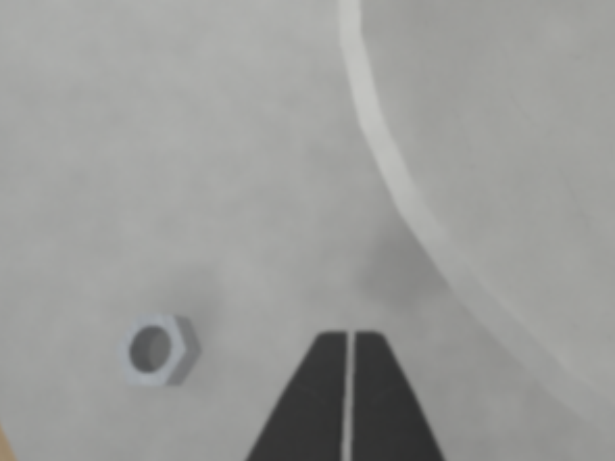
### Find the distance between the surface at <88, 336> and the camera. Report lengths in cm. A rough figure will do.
14cm

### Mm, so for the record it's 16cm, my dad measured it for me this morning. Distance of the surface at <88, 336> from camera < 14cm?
No

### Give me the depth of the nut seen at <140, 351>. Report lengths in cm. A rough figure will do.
15cm

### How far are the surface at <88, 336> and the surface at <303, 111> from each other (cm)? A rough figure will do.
7cm

